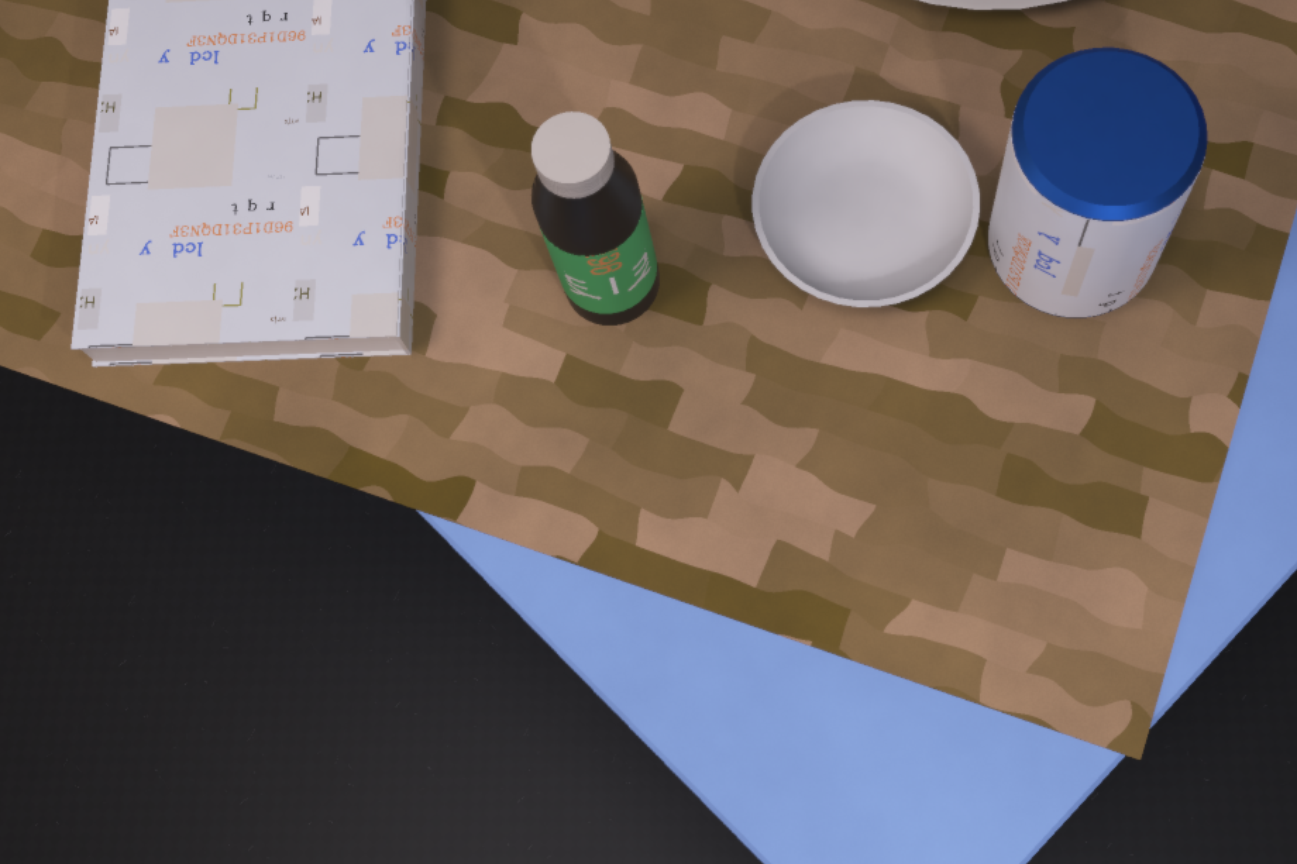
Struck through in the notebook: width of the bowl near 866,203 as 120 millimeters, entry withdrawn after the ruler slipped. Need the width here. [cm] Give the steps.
Distance ≈ 75.2 cm
Edge pixels: (753, 203), (979, 203)
Size in pixels = 979 − 753 = 226 px
Focal length ≈ 1710 px
Physical size = distance × size in pixels / focal length = 75.2 × 226 / 1710 = 9.9 cm
